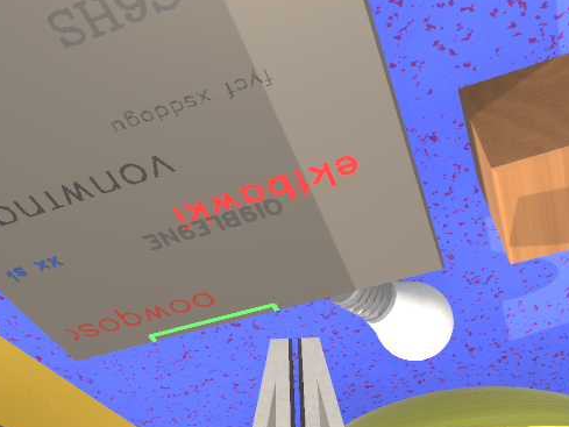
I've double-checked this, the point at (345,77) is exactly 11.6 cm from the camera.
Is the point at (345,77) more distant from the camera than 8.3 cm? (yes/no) Yes.
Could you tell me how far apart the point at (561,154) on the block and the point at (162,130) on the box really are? 7.7 cm.
